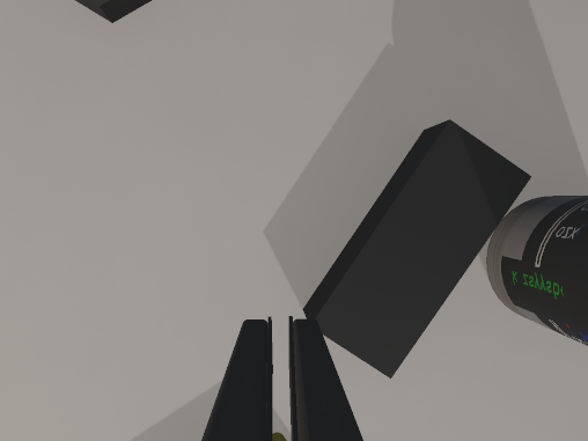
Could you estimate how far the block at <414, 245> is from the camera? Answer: Approximately 0.211 m
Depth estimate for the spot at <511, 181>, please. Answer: Approximately 0.213 m
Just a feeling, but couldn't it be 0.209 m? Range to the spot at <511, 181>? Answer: Approximately 0.213 m
